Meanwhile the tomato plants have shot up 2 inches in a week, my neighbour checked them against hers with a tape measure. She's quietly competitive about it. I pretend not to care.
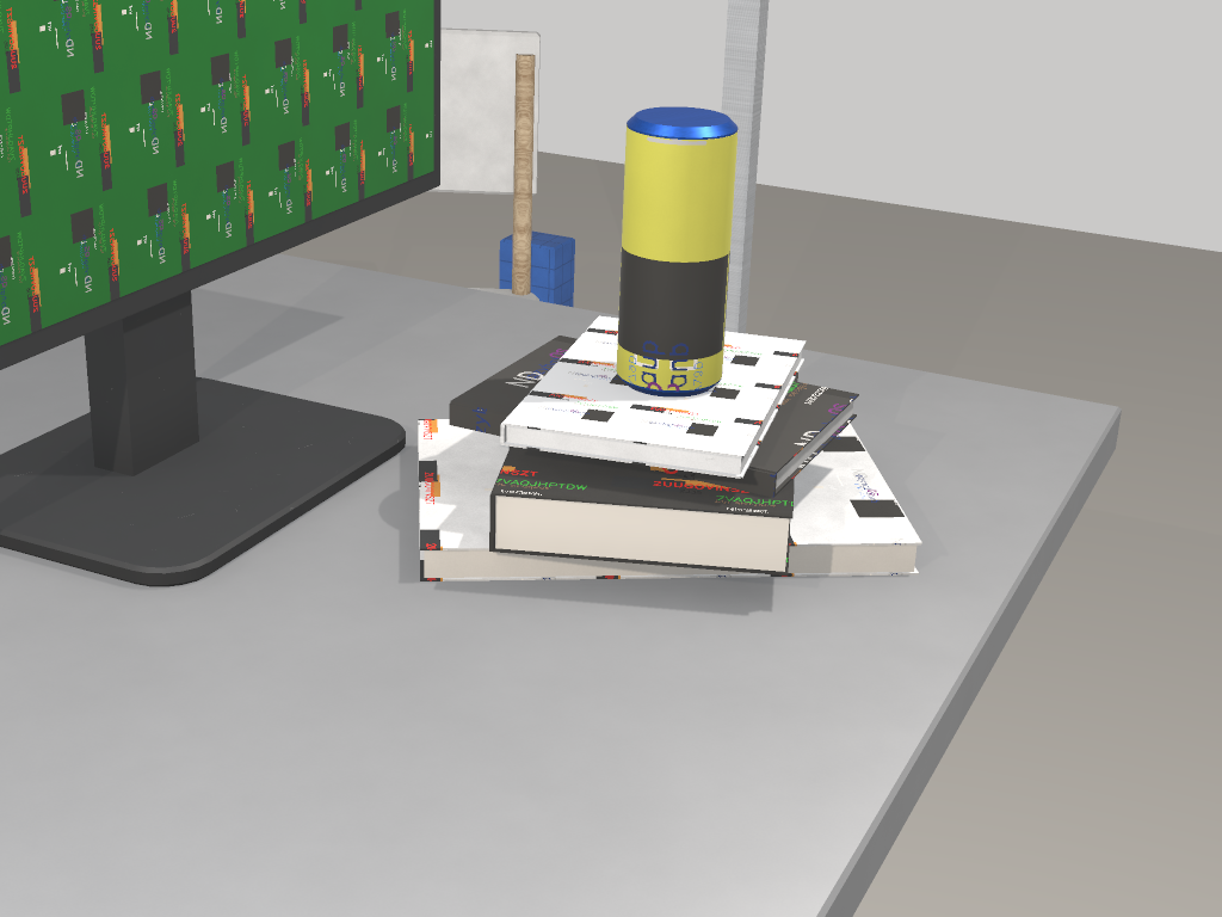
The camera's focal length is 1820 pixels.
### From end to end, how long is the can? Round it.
5 inches.

